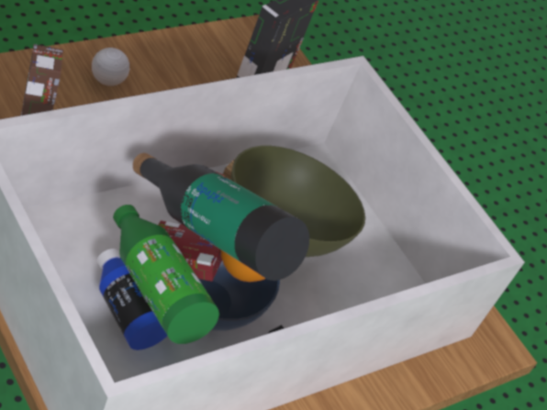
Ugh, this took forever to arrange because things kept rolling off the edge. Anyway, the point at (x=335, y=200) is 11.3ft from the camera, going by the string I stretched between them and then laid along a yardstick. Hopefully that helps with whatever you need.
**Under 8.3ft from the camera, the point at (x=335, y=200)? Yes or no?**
no

